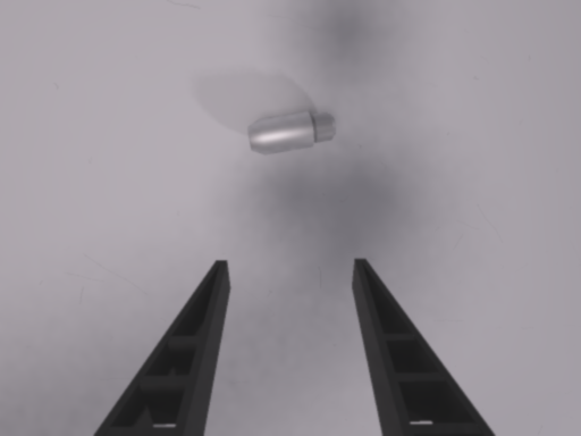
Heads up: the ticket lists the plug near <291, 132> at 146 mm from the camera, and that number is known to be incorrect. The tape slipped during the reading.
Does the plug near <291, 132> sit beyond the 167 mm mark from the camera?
Yes.
